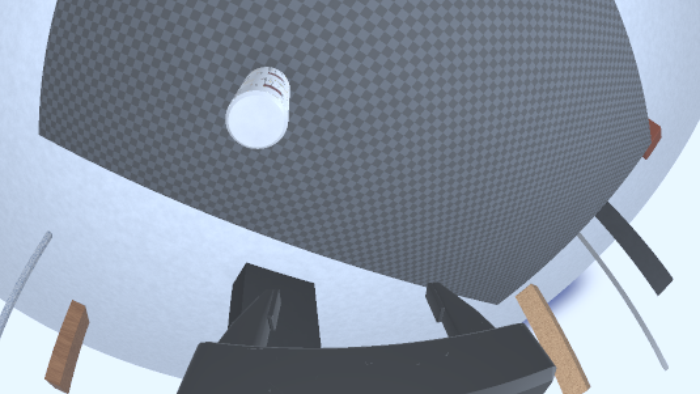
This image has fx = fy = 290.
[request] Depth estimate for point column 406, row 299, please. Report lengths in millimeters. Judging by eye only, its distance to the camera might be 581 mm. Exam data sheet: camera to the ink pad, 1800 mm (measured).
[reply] 2341 mm
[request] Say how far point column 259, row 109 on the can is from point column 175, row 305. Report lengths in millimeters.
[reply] 2371 mm
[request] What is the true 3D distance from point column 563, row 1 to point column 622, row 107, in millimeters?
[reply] 379 mm
